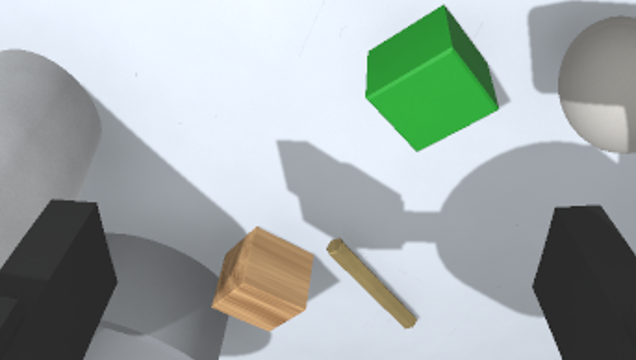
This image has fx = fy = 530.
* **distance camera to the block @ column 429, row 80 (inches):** 5.4
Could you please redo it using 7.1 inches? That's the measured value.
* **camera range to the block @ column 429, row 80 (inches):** 7.1
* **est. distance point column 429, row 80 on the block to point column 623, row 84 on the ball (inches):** 2.7
